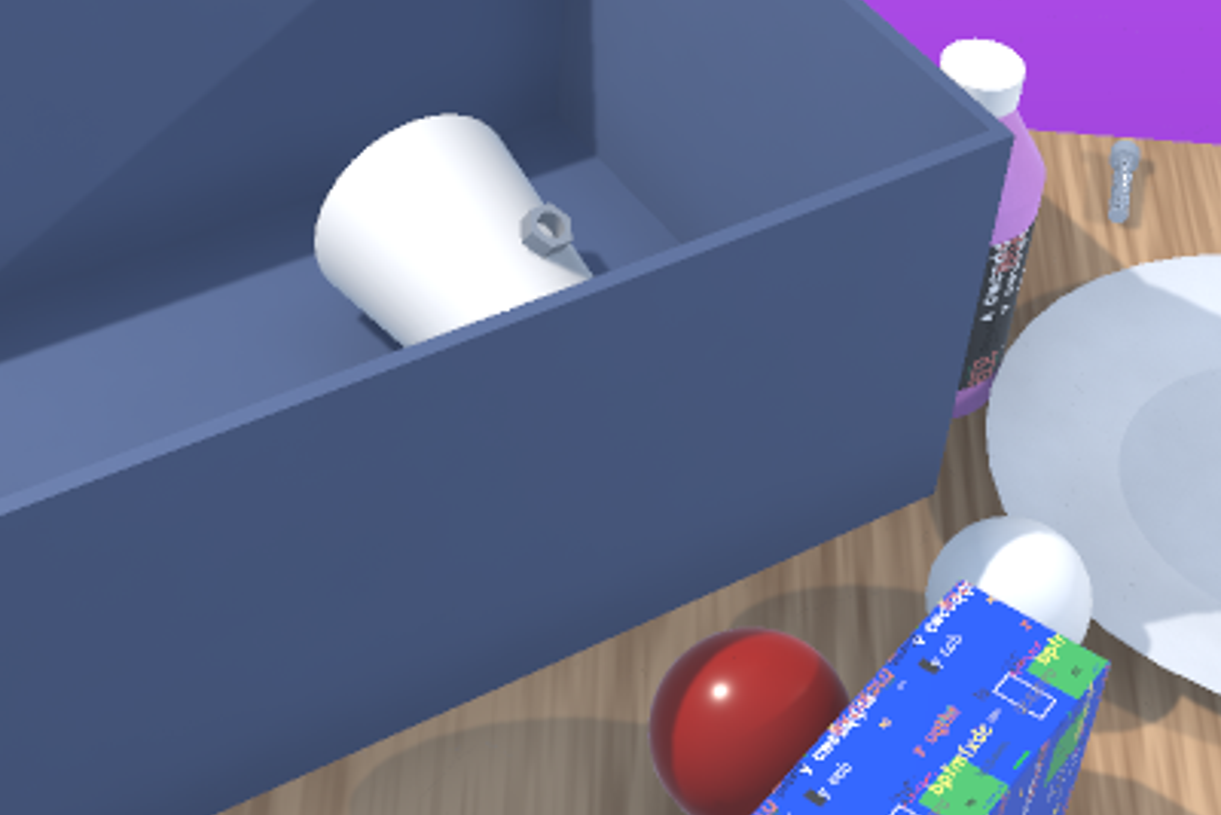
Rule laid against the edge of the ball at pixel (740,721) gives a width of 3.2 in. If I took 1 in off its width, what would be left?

2.2 in.

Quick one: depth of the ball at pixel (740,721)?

45.2 in.

